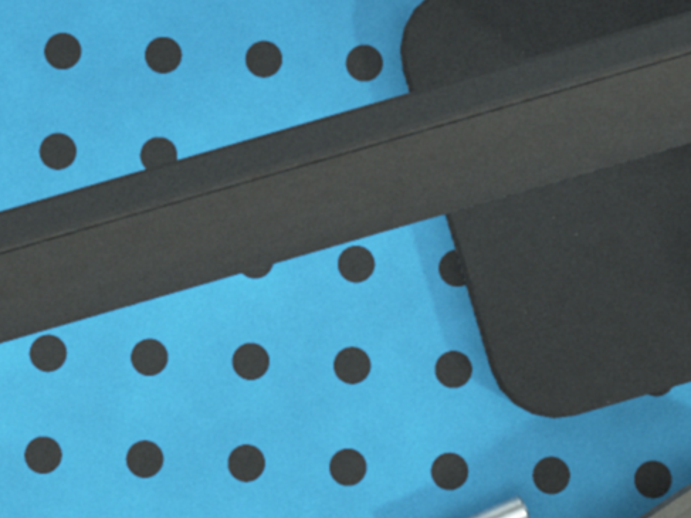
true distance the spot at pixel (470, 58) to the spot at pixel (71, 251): 42.7 cm.
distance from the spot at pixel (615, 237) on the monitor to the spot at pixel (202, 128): 16.3 cm.
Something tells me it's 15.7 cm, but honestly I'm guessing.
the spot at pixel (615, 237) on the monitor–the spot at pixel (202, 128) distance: 16.3 cm.
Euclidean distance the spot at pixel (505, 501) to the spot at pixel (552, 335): 6.5 cm.
